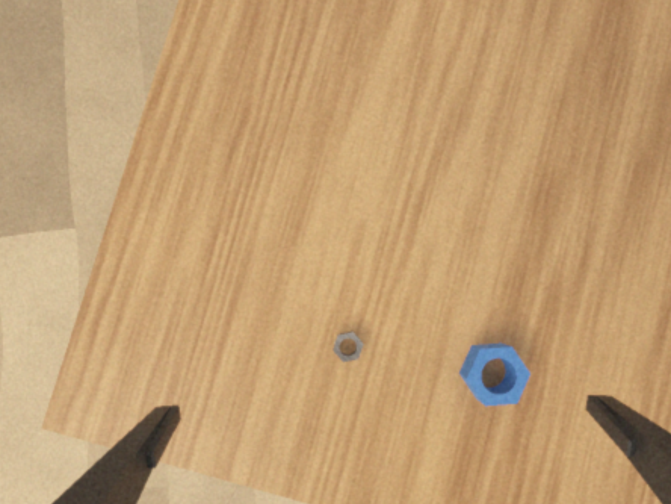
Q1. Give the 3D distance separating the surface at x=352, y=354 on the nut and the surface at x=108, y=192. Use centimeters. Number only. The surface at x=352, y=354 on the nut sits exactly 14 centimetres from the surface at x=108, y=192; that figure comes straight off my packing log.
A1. 14

